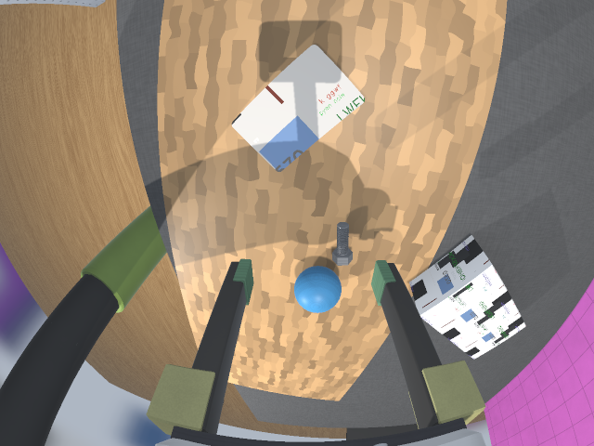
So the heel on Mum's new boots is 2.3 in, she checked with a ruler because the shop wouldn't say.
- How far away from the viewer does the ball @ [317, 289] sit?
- 8.1 in
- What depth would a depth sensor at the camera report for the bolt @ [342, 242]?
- 8.2 in
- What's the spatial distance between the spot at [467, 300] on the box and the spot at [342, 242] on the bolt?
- 4.9 in
